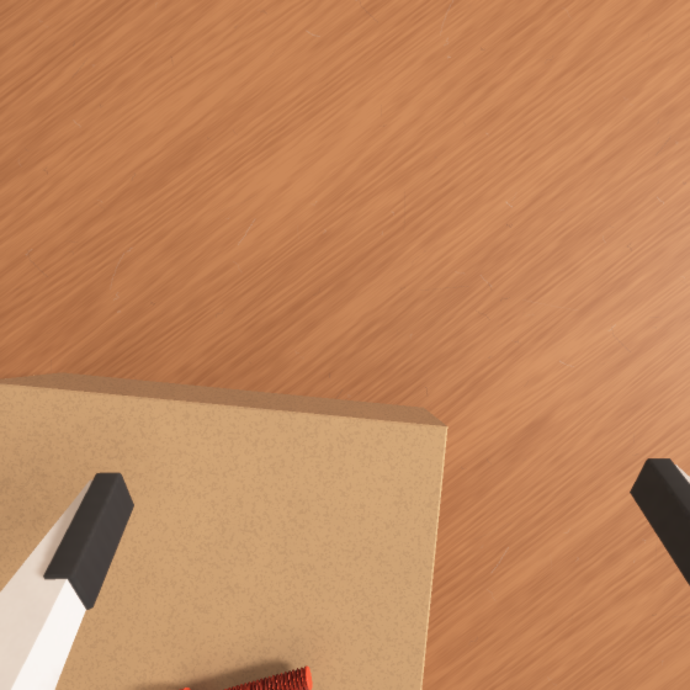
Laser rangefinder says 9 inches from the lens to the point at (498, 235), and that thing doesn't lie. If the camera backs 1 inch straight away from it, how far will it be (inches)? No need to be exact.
10 inches
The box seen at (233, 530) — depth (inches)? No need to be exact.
7 inches
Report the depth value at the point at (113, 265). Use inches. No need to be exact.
9 inches
